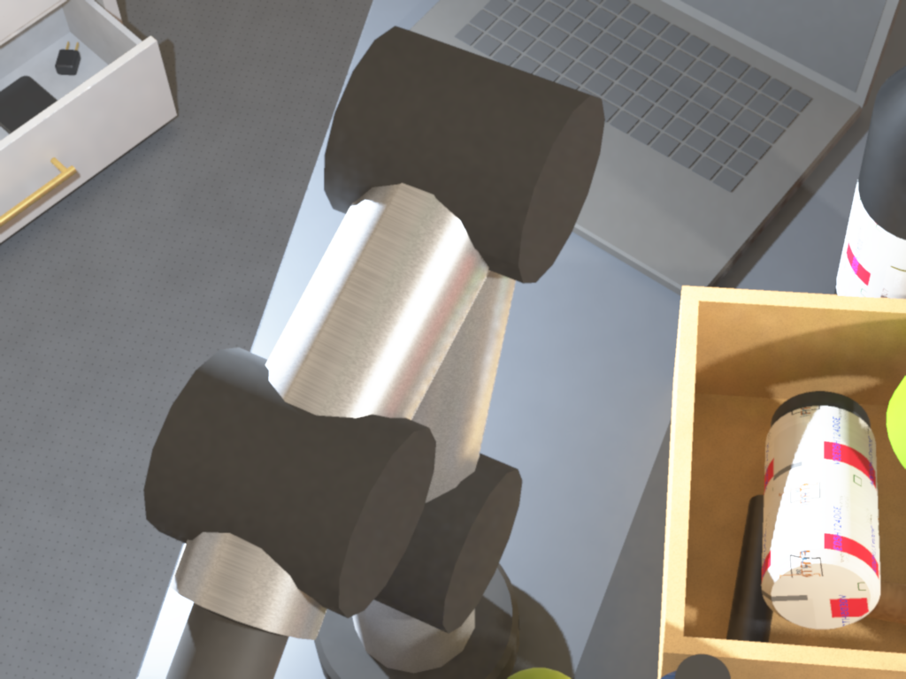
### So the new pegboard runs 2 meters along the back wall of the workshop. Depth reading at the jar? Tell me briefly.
About 1.174 meters from the camera.

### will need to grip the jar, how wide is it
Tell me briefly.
Somewhere near 0.07 meters.

